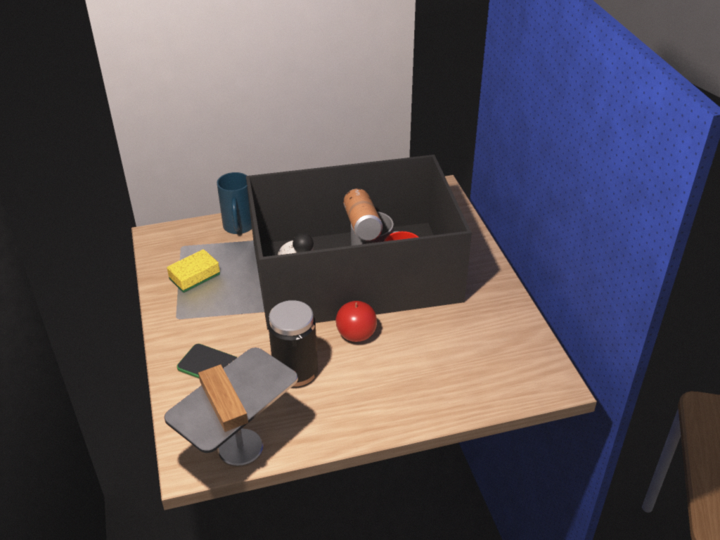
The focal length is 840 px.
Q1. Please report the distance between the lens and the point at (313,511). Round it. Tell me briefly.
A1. The depth is 2.3 m.

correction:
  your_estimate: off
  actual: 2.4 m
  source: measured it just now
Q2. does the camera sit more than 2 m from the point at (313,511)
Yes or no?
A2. Yes.

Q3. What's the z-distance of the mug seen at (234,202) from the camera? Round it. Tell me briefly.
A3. The depth is 1.8 m.

